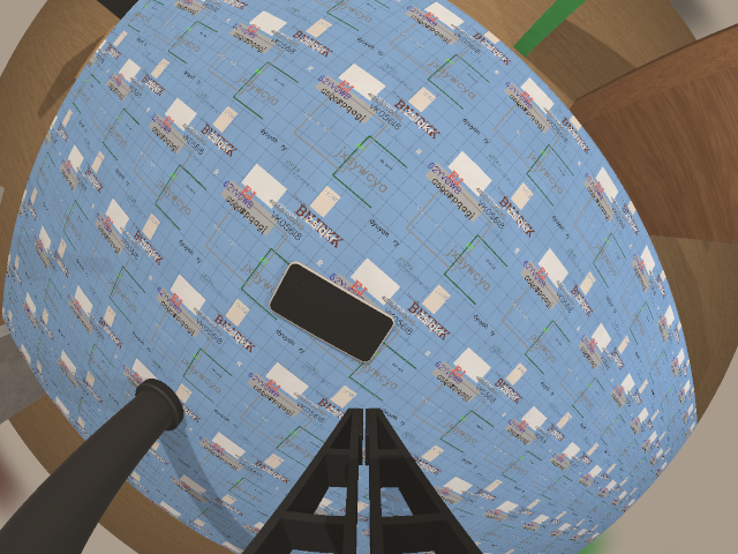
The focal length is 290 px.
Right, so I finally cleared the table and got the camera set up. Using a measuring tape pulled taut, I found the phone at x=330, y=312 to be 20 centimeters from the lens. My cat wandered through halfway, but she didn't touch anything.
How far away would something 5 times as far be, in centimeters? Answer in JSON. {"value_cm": 100}
